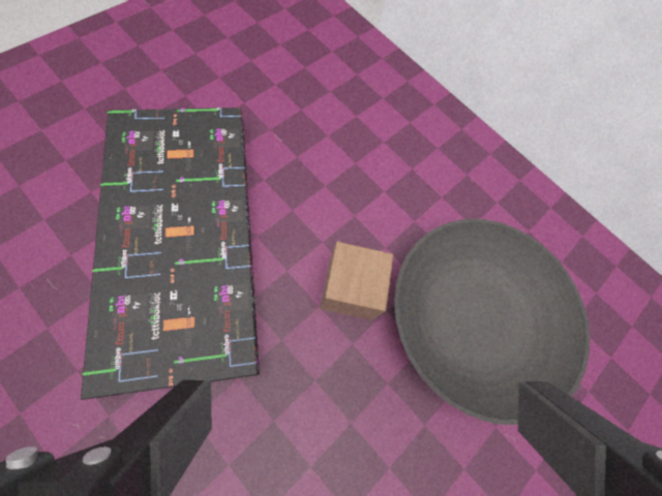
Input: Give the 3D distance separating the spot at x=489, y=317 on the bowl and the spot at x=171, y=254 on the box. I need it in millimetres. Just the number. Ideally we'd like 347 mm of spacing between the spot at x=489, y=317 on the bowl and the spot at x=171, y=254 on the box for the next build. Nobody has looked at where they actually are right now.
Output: 251
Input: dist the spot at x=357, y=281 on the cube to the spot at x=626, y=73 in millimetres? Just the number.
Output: 522
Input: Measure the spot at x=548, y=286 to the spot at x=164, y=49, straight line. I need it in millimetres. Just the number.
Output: 412
